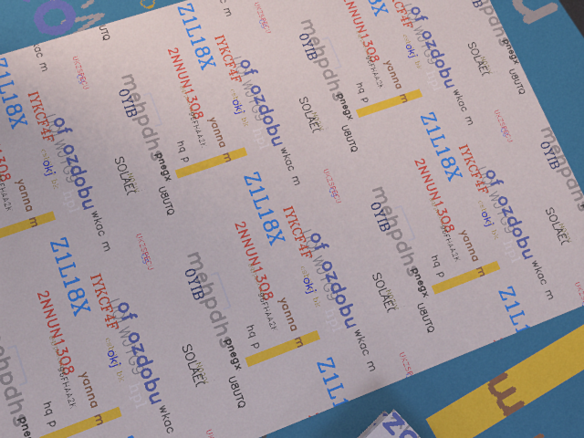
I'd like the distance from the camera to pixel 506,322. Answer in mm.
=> That's 382mm.
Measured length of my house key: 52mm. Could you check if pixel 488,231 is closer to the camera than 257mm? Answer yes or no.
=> no
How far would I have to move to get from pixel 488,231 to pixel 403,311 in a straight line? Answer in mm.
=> Close to 59mm.
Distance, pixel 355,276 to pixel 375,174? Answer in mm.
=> Approximately 51mm.
